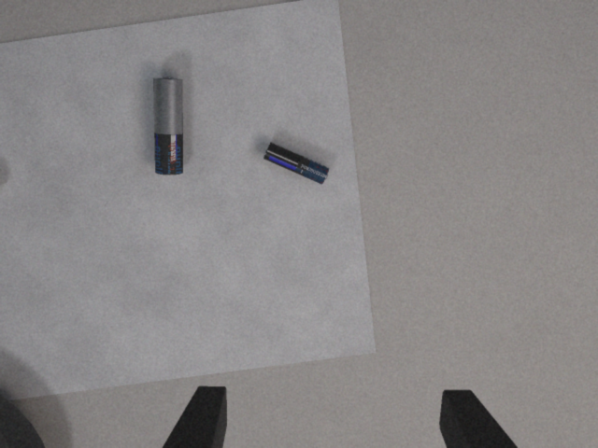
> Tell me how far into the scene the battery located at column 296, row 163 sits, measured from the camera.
The battery located at column 296, row 163 sits about 16.3 inches away.
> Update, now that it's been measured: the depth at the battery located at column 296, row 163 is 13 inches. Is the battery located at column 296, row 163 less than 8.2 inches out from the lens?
no
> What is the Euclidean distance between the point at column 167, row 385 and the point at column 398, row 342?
It comes to 6.5 inches.
